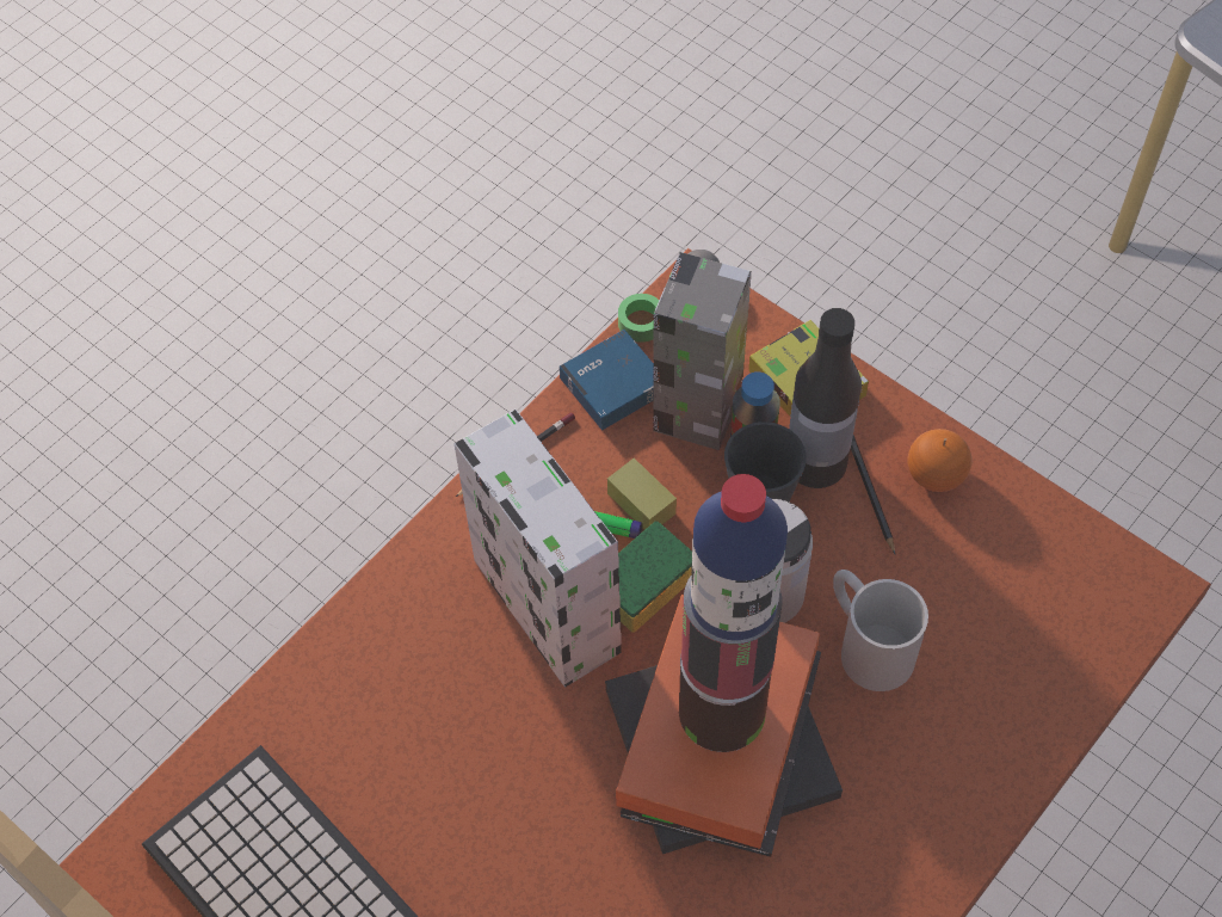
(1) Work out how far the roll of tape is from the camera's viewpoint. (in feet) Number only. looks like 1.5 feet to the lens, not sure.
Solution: 6
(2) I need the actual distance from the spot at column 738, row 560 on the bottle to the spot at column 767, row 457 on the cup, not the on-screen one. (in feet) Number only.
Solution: 1.6
